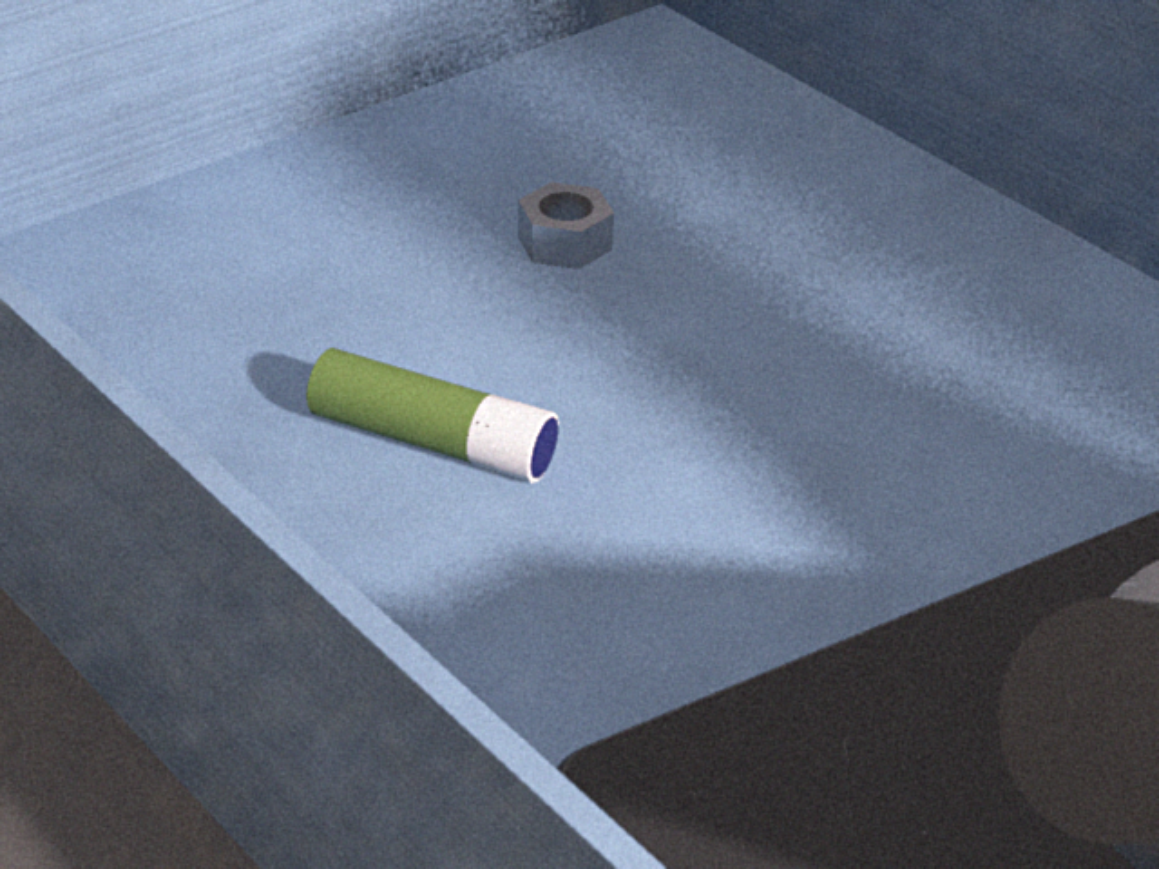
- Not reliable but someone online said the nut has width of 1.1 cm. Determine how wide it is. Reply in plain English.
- Width-wise, the nut comes in at 2.1 cm.
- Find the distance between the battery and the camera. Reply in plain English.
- Along the camera's viewing axis, the battery is 44.8 cm out.
